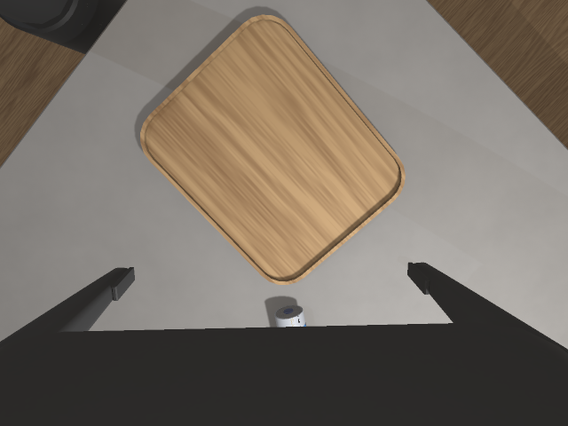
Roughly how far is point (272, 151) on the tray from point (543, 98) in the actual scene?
45.5 in
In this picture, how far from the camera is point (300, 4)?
16.2 in
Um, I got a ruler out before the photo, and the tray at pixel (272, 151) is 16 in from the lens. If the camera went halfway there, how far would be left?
8 in
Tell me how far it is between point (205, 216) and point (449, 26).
11.8 in
